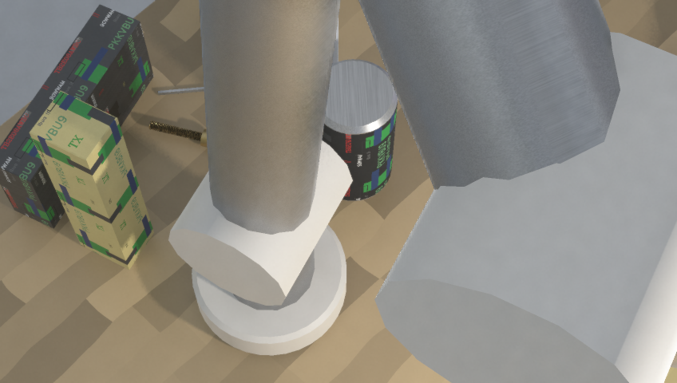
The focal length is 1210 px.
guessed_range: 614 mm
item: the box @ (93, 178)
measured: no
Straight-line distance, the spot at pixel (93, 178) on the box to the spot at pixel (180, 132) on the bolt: 199 mm.
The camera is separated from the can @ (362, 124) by 904 mm.
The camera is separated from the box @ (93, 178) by 838 mm.
